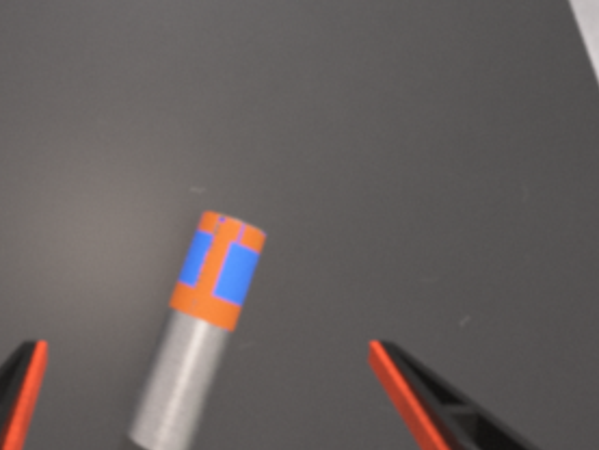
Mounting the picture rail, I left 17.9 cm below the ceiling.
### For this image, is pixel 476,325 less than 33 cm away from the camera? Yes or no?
Yes.

